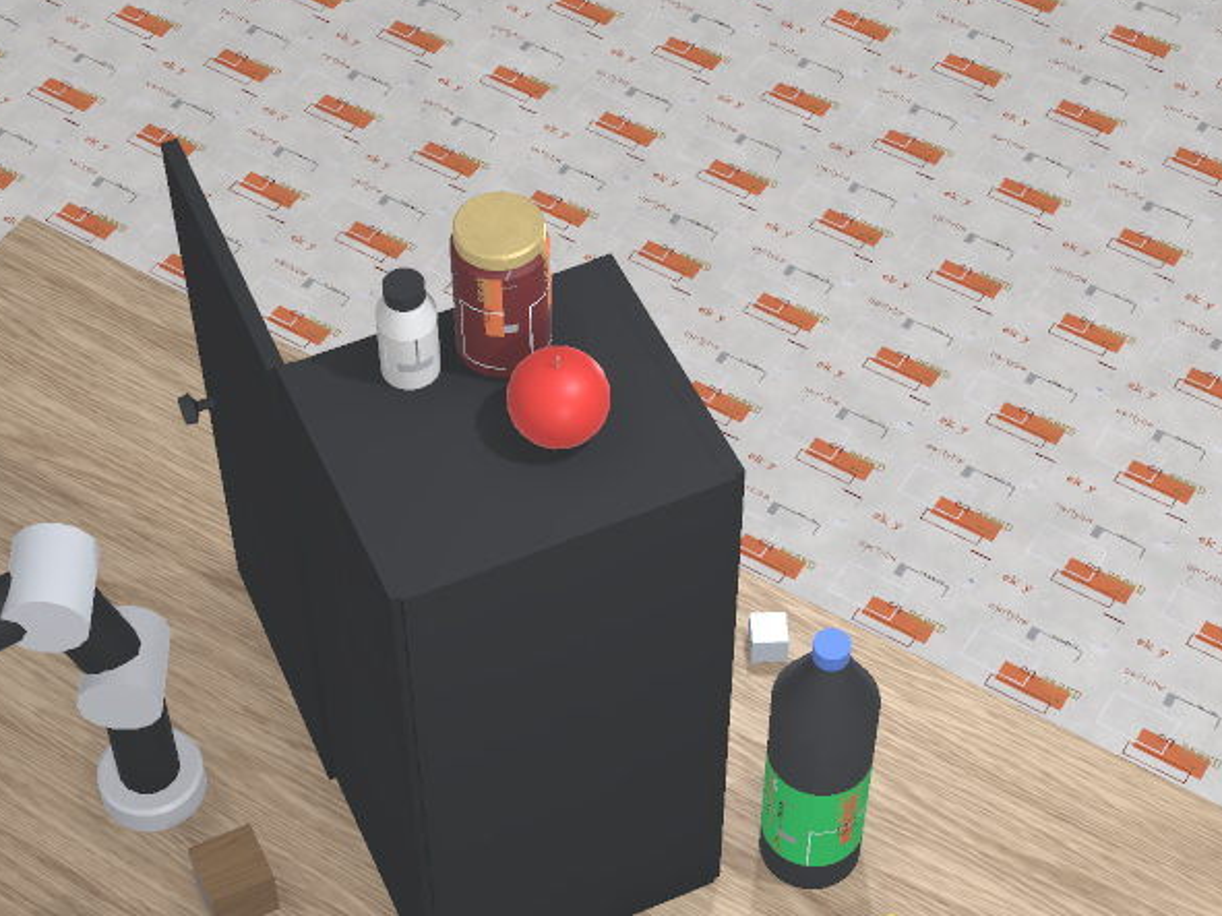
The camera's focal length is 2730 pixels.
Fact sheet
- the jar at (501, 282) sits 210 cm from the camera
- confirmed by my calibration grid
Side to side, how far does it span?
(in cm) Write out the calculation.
Distance from the camera = 210.0 cm (as stated)
Opposite edges: (453, 287), (548, 283)
Size in pixels = √((548 - 453)² + (287 - 283)²) = 95 px
Real size = distance from the camera · size in pixels / focal length = 210.0 · 95 / 2730 = 7.3 cm
